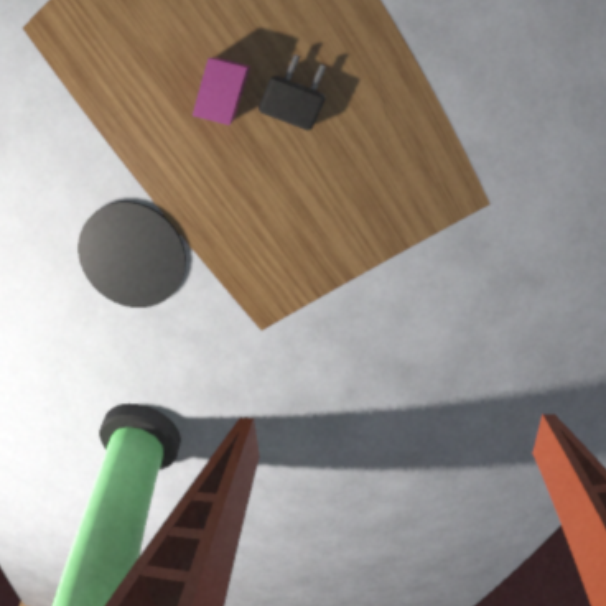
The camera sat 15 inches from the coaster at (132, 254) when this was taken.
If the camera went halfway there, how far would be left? Going by the figure you gave, it's 7.5 inches.
